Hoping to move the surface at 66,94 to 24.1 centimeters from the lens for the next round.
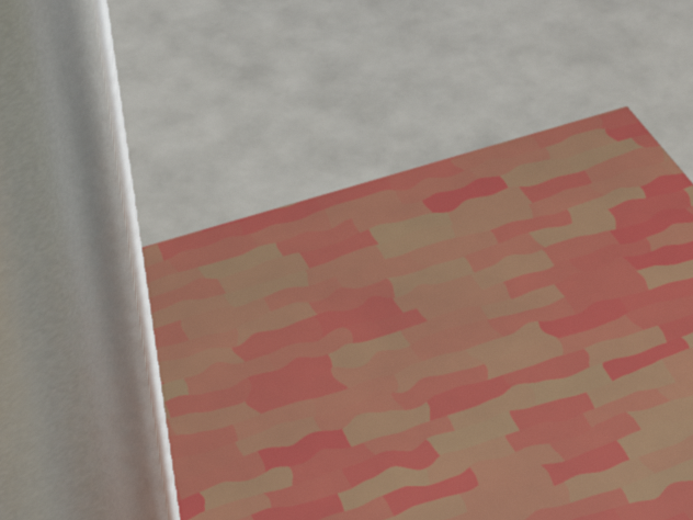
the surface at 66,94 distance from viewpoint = 32.9 centimeters
